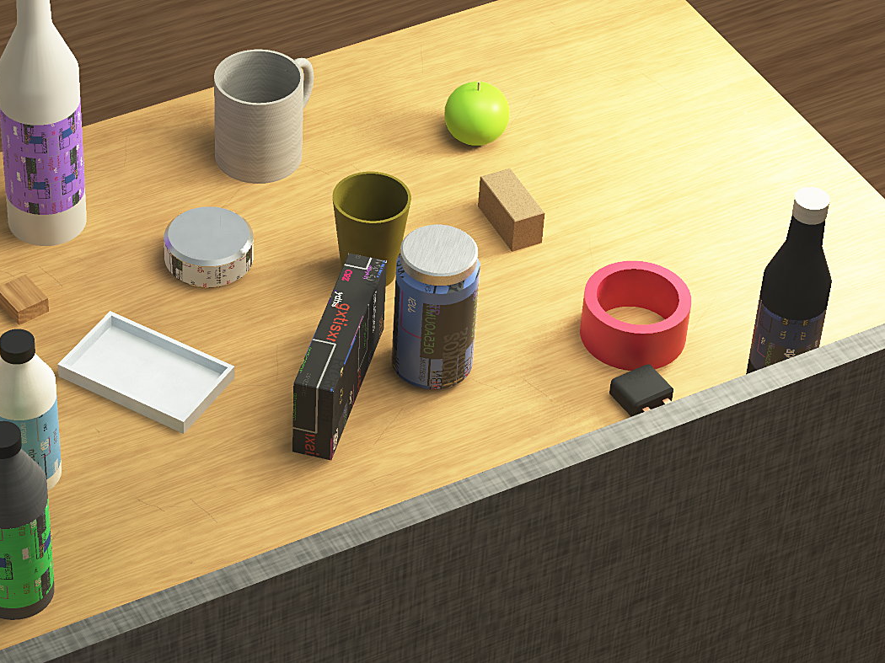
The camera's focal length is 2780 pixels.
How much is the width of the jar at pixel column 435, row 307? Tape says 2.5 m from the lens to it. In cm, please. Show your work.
Depth ≈ 250.0 cm (from the question)
Endpoints: (394, 304), (476, 309)
Span in pixels = sqrt((476 - 394)^2 + (309 - 304)^2) = 82 px
Physical span = depth * span in pixels / focal length = 250.0 * 82 / 2780 = 7.4 cm
